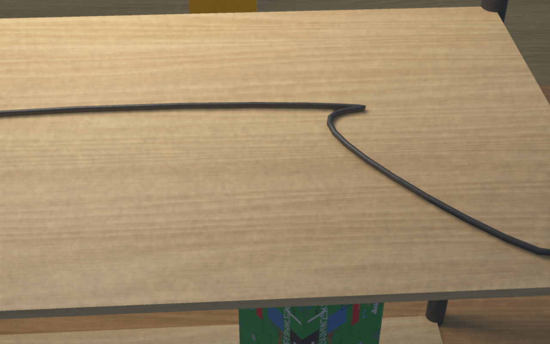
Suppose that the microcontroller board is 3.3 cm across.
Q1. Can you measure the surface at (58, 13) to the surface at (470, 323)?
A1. Around 225.2 cm.

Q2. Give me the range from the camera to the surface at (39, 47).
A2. Around 48.7 cm.

